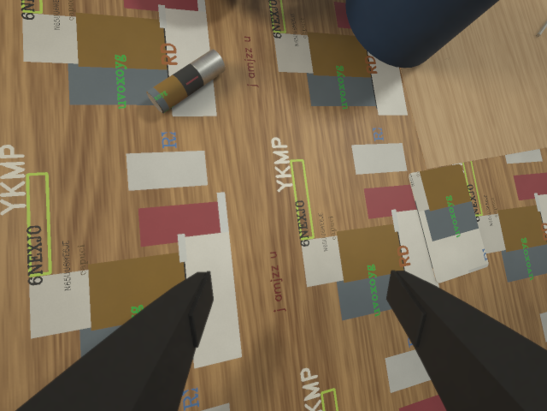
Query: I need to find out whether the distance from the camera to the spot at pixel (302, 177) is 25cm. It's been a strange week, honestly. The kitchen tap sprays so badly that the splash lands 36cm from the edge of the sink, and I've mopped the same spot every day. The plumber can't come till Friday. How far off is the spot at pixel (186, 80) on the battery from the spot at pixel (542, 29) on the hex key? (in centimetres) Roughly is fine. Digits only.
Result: 35
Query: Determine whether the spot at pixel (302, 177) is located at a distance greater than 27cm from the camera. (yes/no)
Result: no
